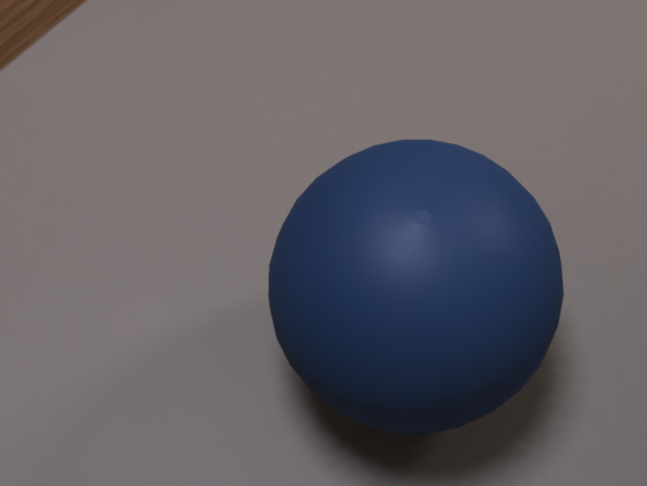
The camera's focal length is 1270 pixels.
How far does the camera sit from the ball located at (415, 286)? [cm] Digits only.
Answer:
25.7
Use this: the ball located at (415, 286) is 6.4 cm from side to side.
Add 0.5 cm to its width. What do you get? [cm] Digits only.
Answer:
6.9
